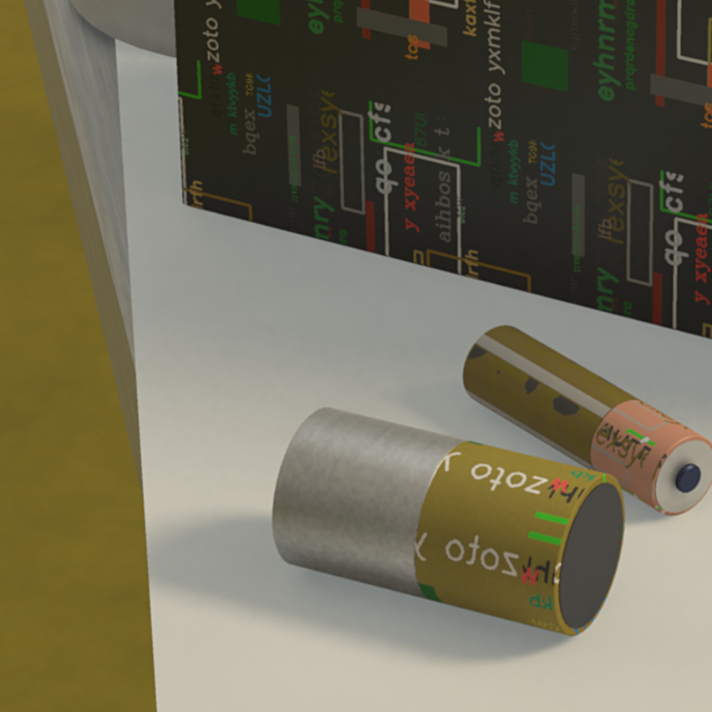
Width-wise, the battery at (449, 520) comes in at 2.6 cm.
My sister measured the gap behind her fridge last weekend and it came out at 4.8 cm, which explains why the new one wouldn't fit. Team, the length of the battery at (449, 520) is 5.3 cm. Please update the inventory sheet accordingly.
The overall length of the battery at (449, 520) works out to 5.3 cm.
